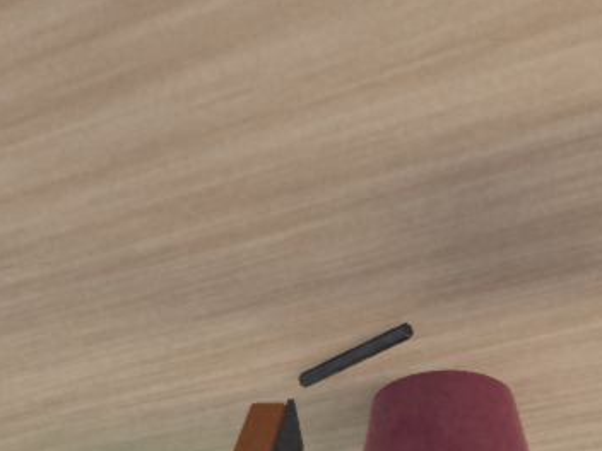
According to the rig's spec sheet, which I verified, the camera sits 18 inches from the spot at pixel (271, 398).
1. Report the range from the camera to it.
In camera coordinates, the spot at pixel (271, 398) has a depth of 18 inches.
